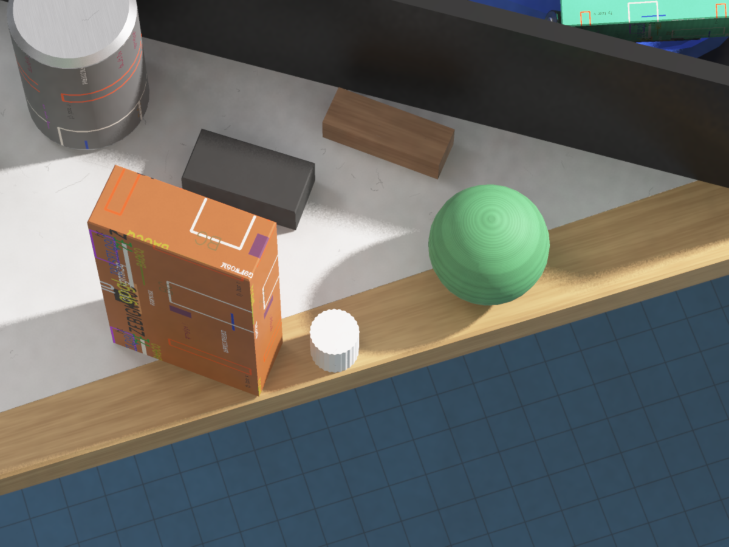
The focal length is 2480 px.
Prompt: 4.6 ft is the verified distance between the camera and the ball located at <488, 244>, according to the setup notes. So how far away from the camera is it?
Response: 4.6 ft

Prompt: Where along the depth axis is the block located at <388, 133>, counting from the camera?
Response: 4.9 ft

